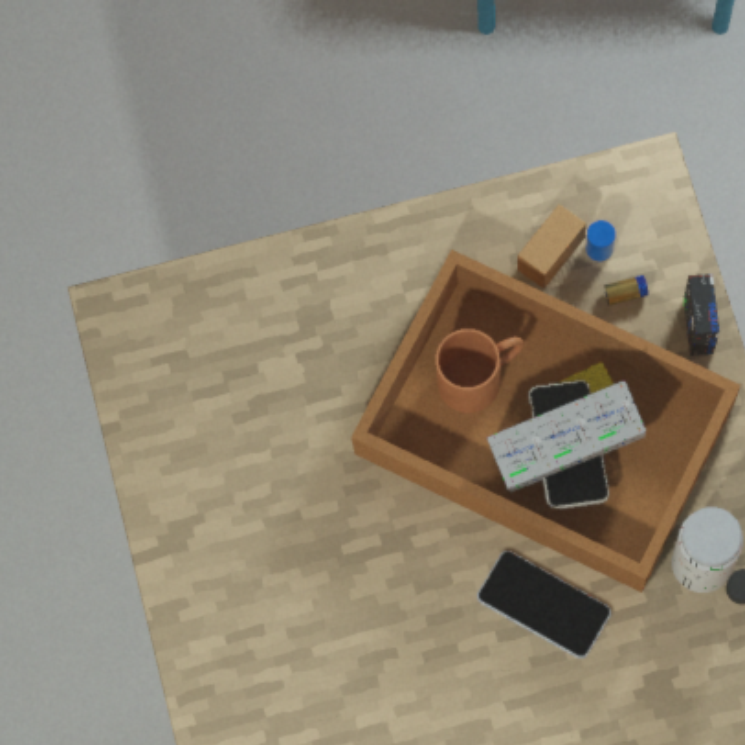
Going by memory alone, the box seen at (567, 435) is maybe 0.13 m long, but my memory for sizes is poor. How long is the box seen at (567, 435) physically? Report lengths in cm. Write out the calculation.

Distance from the camera ≈ 267.0 cm
Edge pixels: (498, 465), (635, 408)
Apparent size = √((635 − 498)² + (465 − 408)²) = 148 px
Focal length ≈ 2330 px
Physical size = distance from the camera × apparent size ÷ focal length = 267.0 × 148 ÷ 2330 = 17.0 cm
